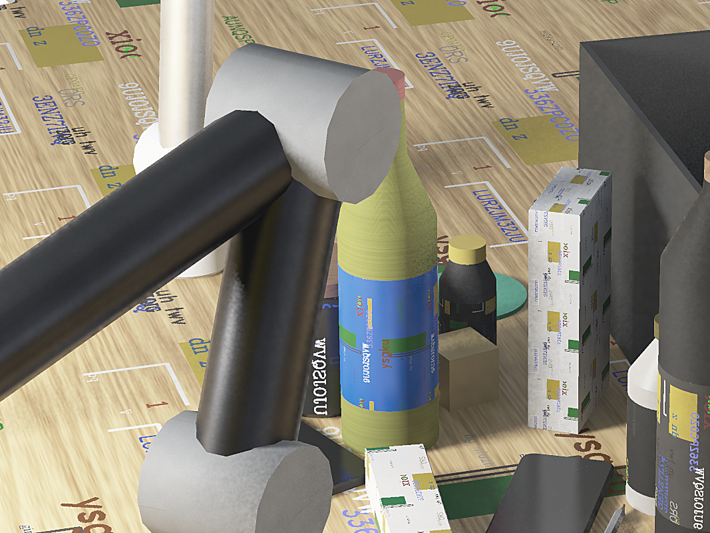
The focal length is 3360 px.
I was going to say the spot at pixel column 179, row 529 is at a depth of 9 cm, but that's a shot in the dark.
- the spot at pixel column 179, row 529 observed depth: 222 cm.
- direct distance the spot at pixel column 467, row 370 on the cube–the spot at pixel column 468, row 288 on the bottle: 7 cm.
